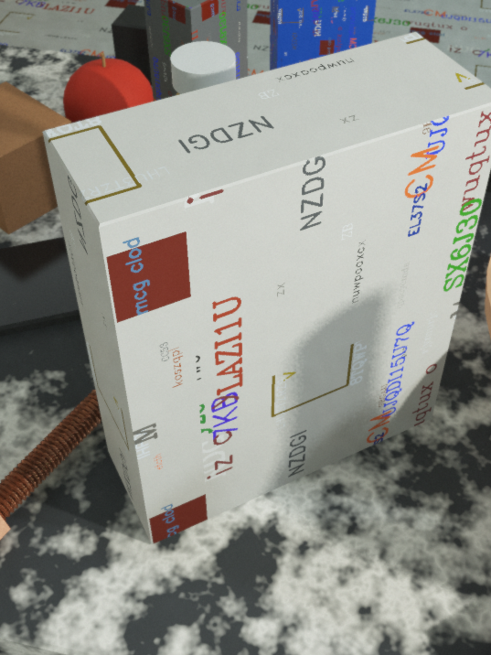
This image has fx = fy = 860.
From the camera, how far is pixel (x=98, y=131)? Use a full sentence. The camera sees pixel (x=98, y=131) at a depth of 31 cm.
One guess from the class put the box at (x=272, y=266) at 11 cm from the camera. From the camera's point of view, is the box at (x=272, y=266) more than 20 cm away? Yep.
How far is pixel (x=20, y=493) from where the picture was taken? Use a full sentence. Pixel (x=20, y=493) sits 43 cm from the camera.
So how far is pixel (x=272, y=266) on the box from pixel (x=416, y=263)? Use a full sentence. The Euclidean distance from pixel (x=272, y=266) on the box to pixel (x=416, y=263) measures 8 cm.
